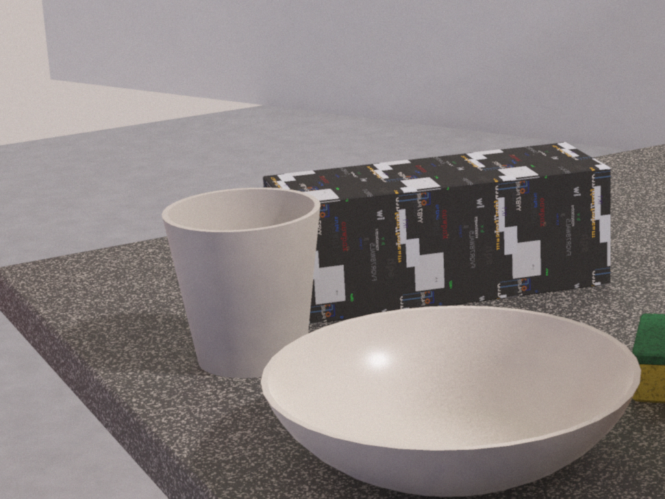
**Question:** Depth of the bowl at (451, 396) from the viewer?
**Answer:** 76 centimeters

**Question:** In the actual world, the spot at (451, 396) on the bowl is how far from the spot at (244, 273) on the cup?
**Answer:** 12.5 centimeters

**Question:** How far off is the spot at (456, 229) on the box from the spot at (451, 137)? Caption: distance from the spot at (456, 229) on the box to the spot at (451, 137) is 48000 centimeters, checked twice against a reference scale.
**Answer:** Roughly 404.8 centimeters. The 48000 centimeters figure must have the wrong number or unit.

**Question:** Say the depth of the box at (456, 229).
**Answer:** 89.7 centimeters

